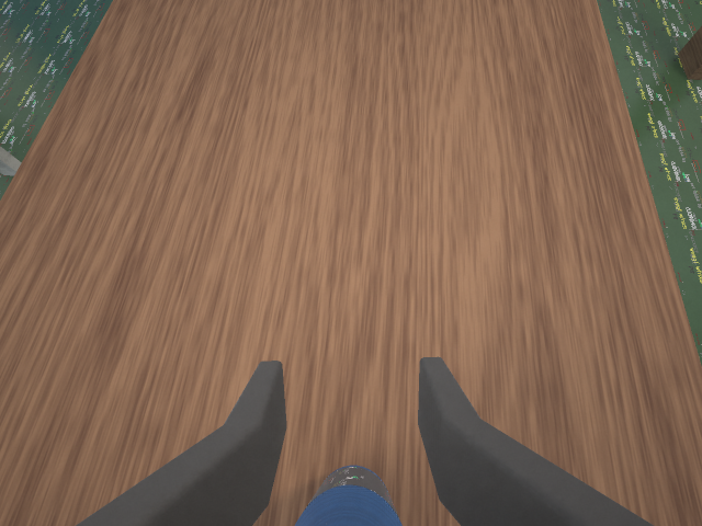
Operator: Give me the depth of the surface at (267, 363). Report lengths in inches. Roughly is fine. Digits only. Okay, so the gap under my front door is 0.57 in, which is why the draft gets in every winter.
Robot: 4
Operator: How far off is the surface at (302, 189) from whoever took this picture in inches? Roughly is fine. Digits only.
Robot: 17
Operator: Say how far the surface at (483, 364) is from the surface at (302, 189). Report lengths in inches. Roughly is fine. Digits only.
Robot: 11
